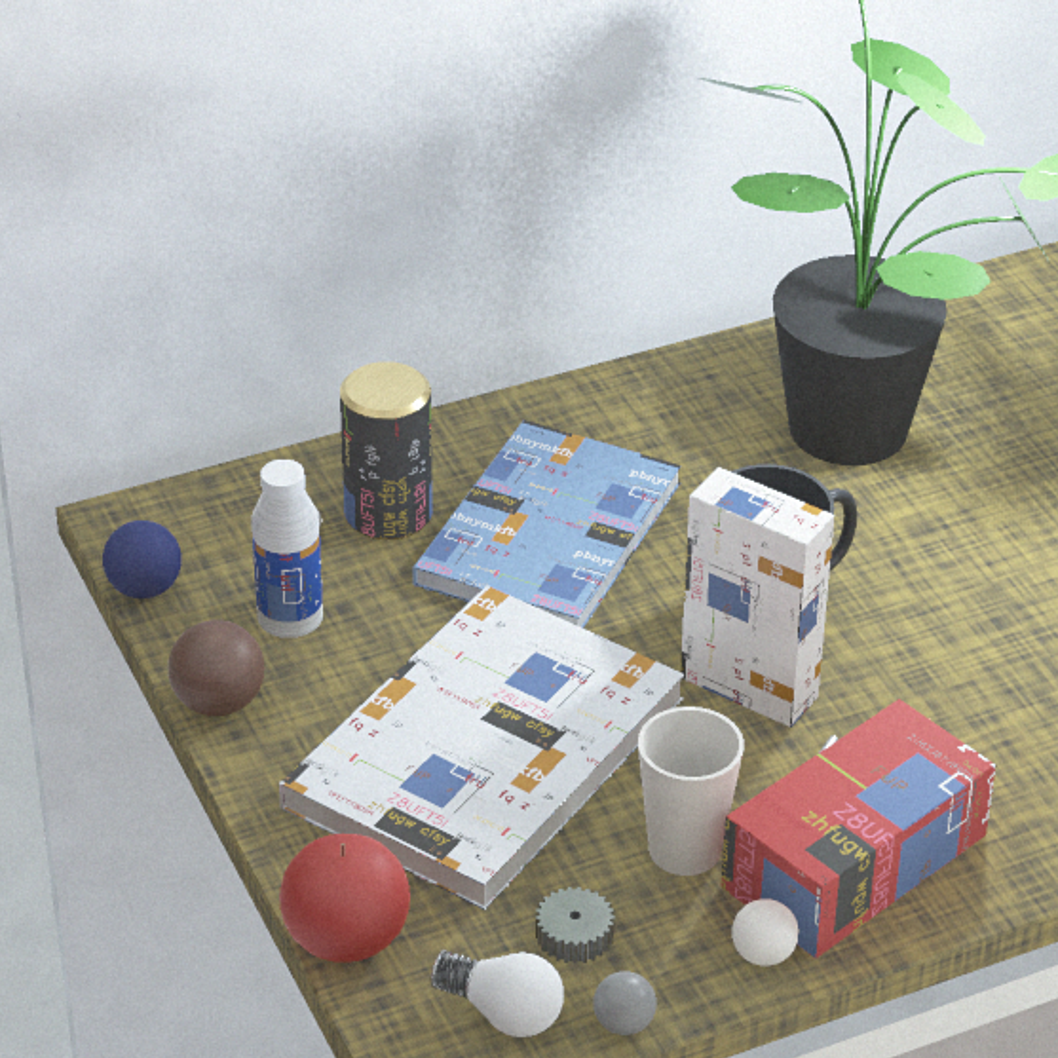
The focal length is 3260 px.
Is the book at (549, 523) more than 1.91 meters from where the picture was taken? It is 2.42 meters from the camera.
yes
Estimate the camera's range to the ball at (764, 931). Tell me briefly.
The ball at (764, 931) is at a depth of 2.09 meters.
